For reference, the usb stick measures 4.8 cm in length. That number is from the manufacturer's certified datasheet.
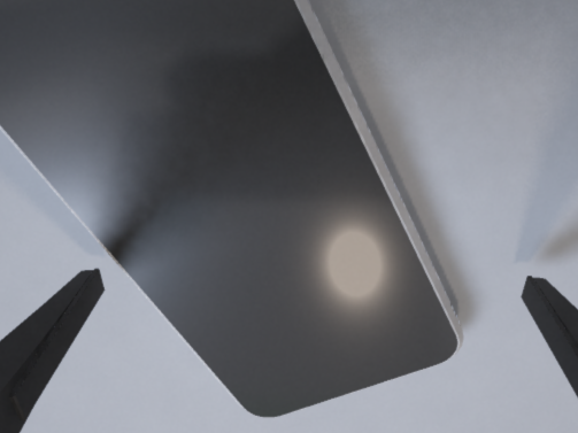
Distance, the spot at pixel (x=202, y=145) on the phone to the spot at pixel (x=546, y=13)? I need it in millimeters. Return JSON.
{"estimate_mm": 75}
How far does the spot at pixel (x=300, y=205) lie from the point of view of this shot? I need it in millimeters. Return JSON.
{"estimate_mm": 106}
